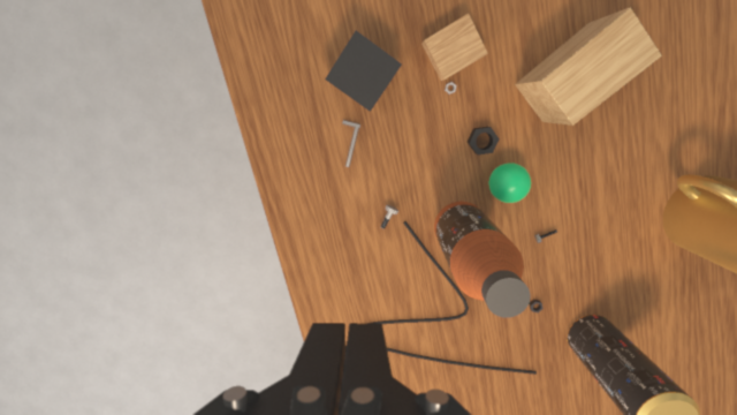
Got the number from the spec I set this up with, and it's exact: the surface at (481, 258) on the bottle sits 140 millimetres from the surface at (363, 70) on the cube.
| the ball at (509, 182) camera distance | 284 millimetres |
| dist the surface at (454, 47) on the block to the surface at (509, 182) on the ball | 101 millimetres |
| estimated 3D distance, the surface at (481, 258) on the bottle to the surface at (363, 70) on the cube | 140 millimetres |
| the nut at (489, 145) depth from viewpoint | 299 millimetres |
